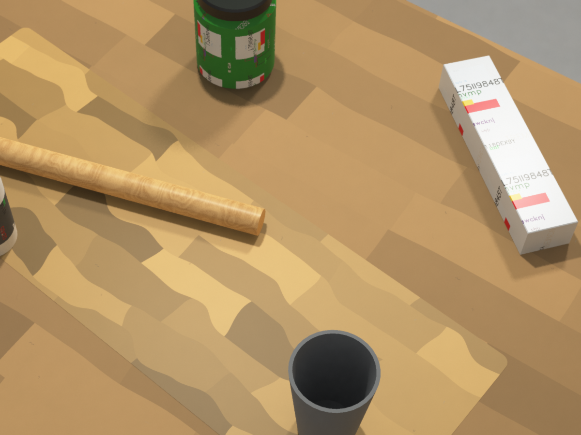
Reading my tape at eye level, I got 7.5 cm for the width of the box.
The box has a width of 7.5 cm.
